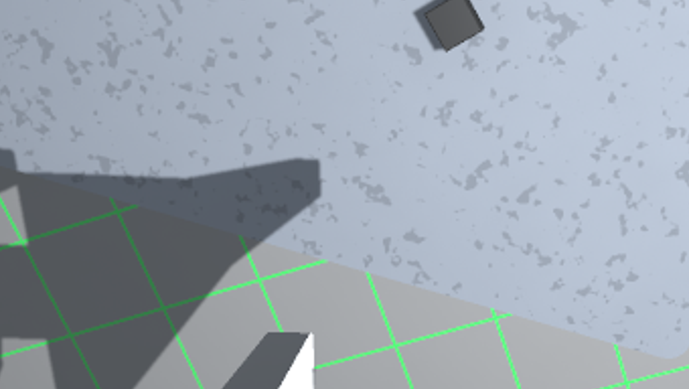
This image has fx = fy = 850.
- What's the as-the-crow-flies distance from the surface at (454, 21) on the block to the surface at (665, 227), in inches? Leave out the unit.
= 5.5
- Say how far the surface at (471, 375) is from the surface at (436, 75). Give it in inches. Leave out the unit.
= 6
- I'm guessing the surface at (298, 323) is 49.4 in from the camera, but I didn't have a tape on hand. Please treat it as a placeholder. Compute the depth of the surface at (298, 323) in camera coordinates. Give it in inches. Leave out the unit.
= 17.4
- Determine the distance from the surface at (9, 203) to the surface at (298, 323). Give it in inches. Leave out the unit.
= 6
